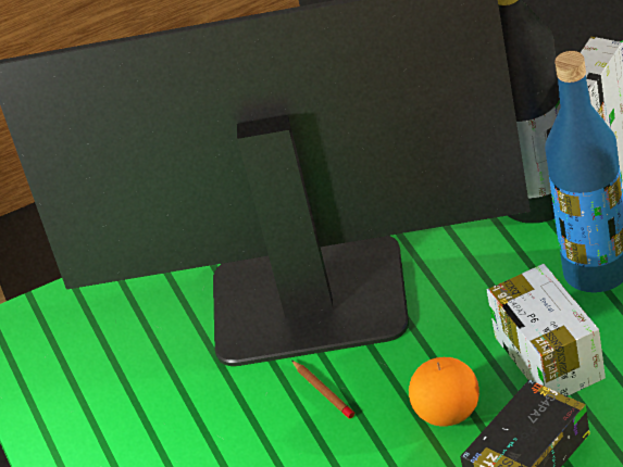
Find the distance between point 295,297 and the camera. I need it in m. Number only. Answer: 2.47
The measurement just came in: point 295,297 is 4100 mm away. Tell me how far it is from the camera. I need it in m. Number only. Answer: 4.1
